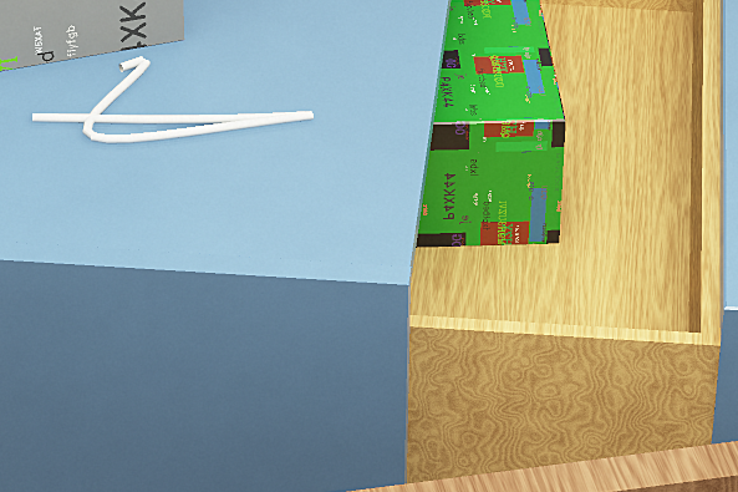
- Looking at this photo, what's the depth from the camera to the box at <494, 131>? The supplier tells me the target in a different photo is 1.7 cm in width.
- 144 cm
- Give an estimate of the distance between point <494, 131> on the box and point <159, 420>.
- 24.6 cm
